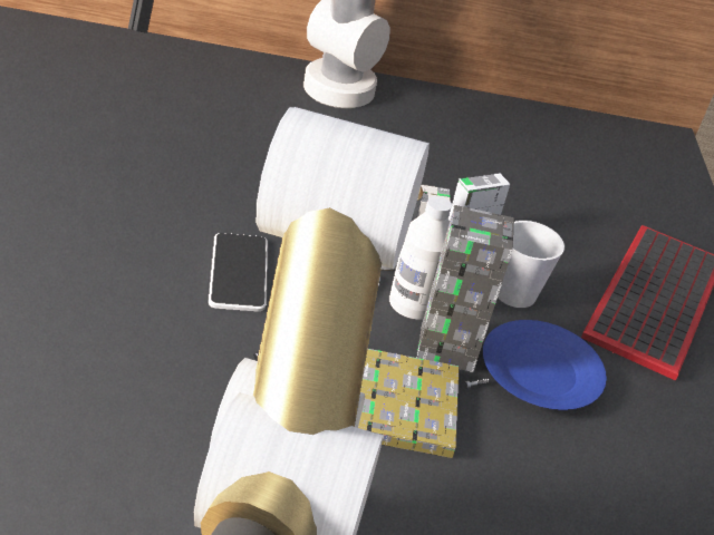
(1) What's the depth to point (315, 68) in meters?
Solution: 1.703 metres
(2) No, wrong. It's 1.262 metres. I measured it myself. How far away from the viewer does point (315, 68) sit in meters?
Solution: 1.262 metres
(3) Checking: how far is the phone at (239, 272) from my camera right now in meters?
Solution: 0.96 metres
